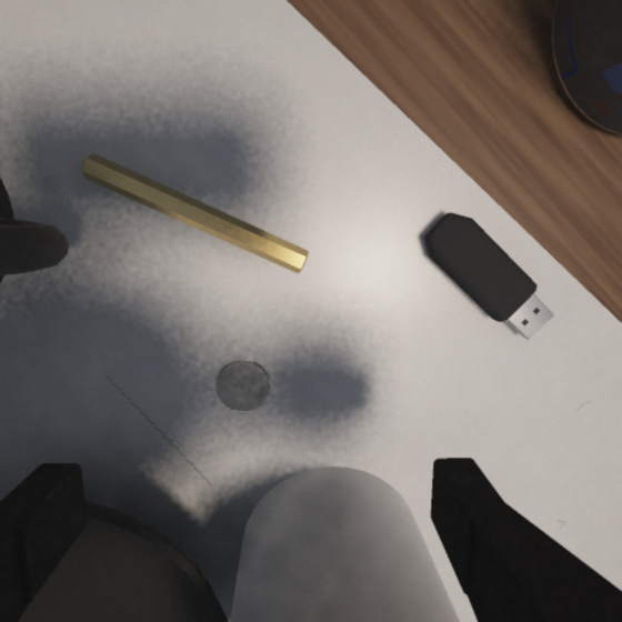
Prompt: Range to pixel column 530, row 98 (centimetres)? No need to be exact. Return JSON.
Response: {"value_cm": 14}

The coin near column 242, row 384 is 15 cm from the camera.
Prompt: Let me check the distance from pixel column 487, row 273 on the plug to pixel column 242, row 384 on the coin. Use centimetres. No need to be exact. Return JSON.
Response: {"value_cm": 9}

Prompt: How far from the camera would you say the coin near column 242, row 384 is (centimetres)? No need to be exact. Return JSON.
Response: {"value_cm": 15}

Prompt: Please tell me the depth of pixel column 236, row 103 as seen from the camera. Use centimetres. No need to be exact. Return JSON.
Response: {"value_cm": 14}

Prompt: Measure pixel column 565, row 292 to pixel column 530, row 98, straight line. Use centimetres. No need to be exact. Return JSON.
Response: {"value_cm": 7}

